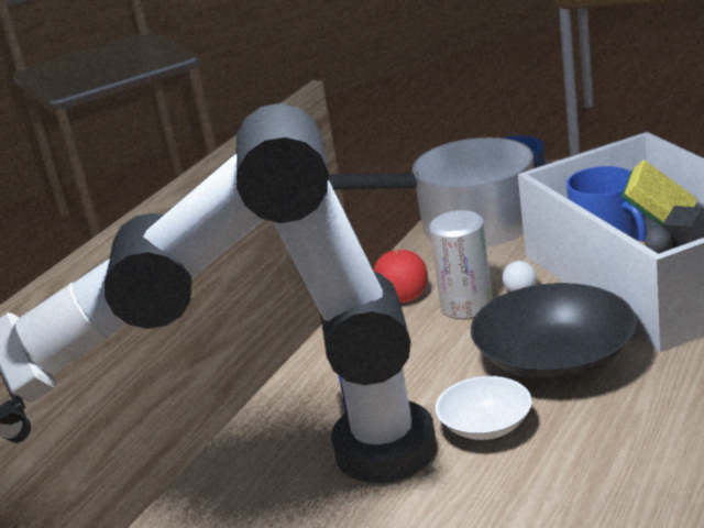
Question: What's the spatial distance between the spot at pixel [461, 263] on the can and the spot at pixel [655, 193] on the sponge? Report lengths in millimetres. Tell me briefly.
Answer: Around 252 millimeters.

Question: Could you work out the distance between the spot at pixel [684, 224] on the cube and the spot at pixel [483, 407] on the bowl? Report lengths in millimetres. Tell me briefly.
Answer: That's roughly 329 millimeters.

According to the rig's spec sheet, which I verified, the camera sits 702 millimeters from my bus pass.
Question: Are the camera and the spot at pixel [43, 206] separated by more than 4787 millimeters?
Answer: No

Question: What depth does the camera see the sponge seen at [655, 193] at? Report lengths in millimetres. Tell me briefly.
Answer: Depth: 1411 millimeters.

